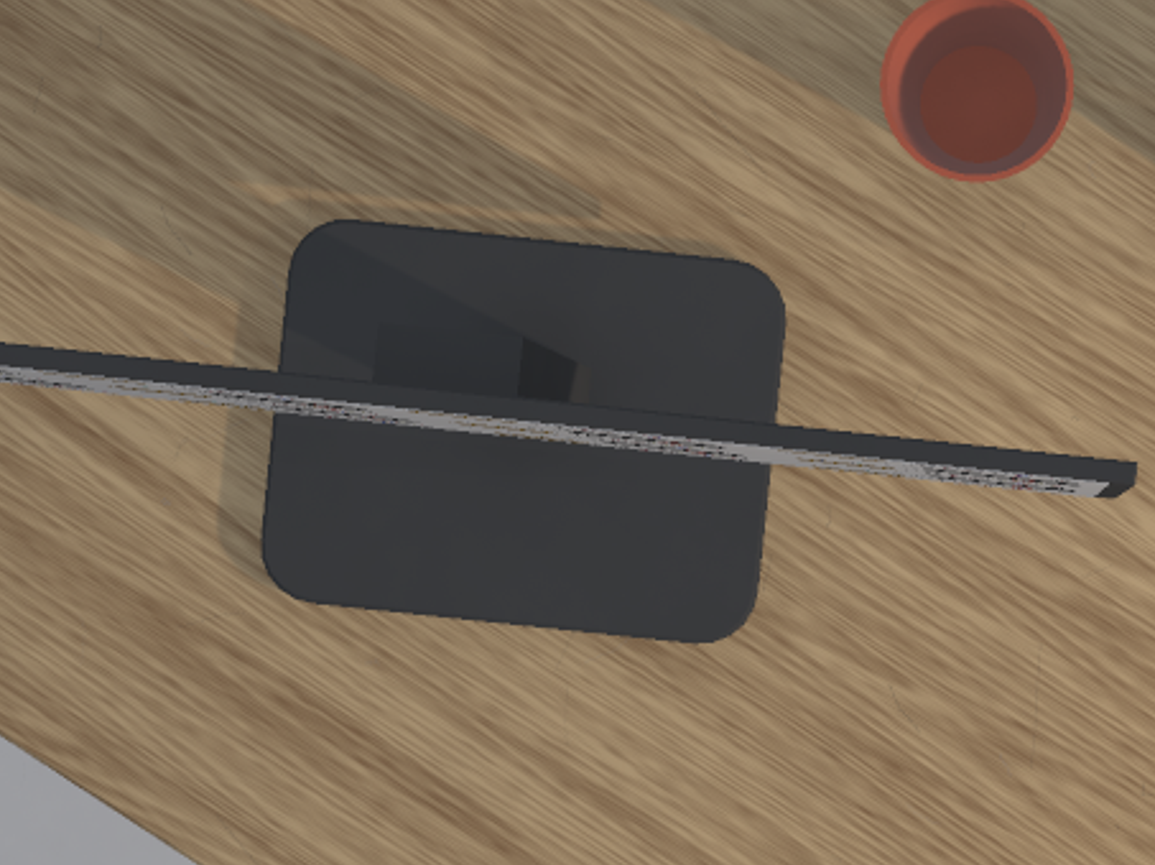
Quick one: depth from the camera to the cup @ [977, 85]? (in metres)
1.94 m
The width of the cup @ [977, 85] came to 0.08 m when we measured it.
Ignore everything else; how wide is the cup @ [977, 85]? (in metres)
0.08 m
